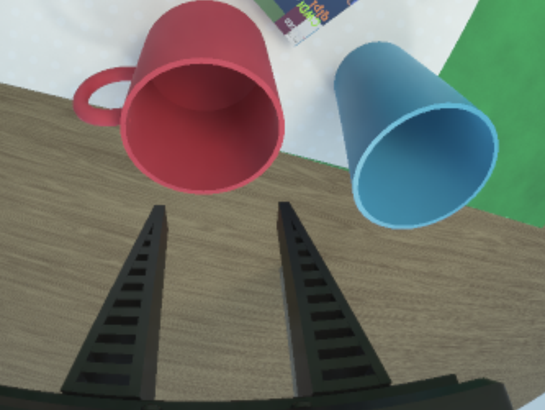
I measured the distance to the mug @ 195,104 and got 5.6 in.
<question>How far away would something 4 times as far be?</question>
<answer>22.4 in</answer>
